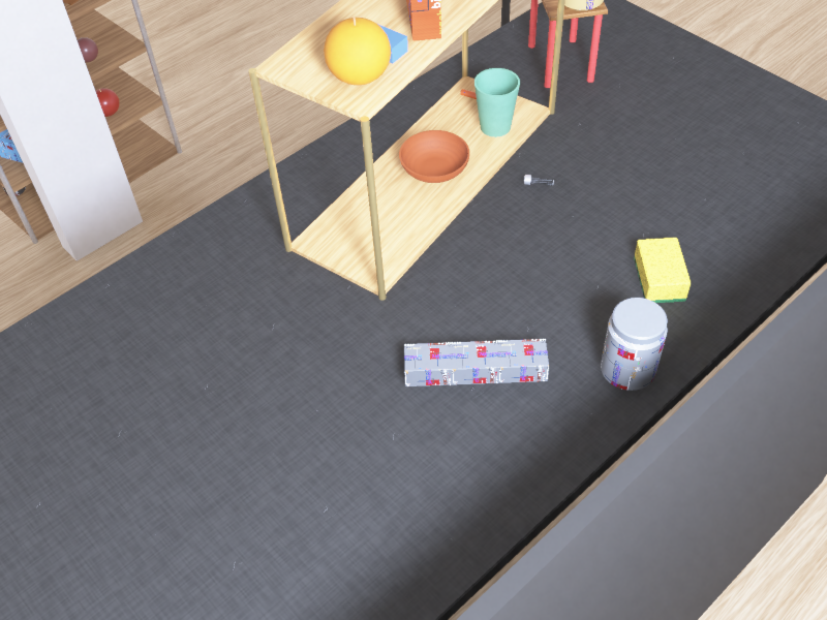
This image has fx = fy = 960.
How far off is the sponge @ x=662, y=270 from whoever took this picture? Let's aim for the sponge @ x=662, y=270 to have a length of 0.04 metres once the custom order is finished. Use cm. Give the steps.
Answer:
Physical size ~ 9.4 cm
Edges: (654, 239), (670, 301)
Size in the image = sqrt((670 - 654)**2 + (301 - 239)**2) = 64 px
Distance from the camera = focal length * physical size / size in the image = 960 * 9.4 / 64 = 141.0 cm
